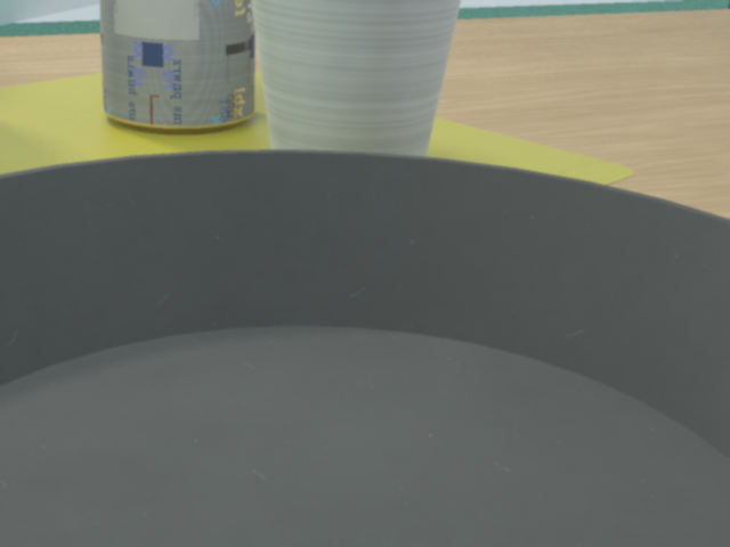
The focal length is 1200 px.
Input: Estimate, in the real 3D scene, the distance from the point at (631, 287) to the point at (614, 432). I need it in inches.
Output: 1.7 inches
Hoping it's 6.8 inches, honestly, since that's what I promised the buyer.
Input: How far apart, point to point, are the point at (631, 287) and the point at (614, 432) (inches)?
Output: 1.7 inches
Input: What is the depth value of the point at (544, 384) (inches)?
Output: 11.6 inches
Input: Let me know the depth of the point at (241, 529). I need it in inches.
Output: 9.1 inches
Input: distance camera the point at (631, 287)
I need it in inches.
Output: 11.8 inches
